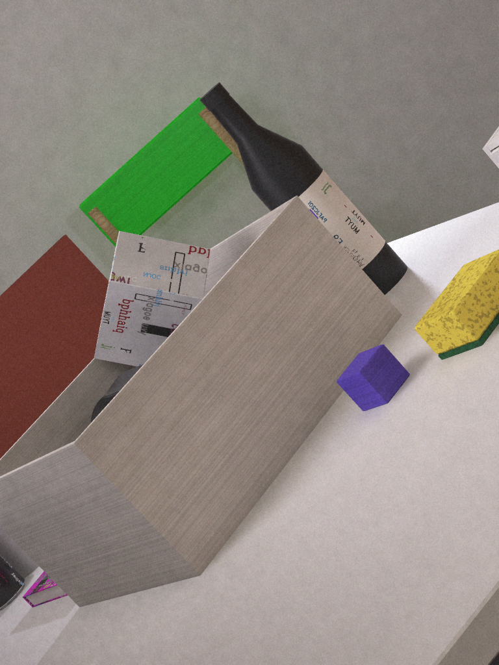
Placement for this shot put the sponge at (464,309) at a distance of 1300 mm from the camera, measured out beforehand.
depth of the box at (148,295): 1544 mm
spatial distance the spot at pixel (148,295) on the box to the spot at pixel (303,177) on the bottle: 239 mm
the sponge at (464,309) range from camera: 1300 mm
